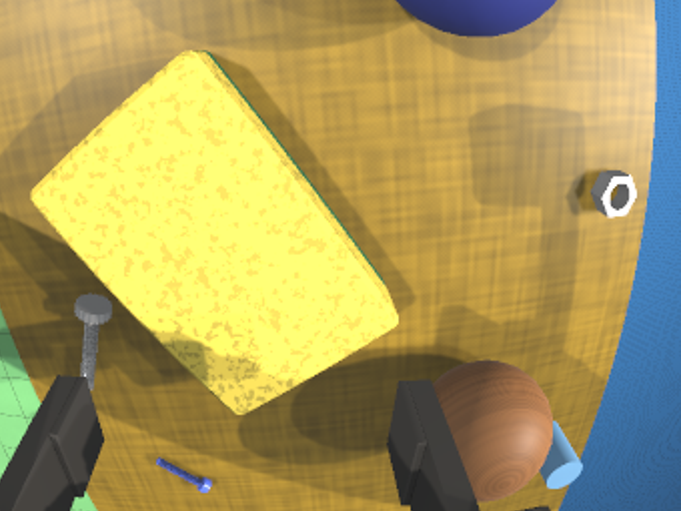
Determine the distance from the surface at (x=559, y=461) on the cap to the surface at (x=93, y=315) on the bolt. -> 8.2 in
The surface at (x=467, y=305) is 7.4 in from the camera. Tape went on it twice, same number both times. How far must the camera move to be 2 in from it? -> 5.4 in
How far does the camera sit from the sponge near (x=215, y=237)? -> 5.3 in
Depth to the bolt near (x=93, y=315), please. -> 6.2 in
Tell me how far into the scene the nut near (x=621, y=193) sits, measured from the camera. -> 6.8 in
